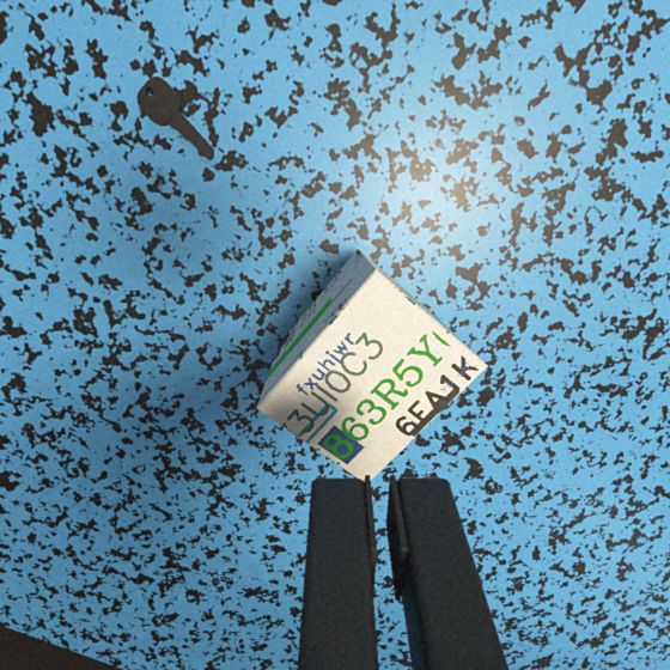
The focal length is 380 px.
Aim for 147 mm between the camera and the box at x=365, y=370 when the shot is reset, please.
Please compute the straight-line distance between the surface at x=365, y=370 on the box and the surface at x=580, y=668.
399 mm.
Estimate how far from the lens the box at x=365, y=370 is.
153 mm.
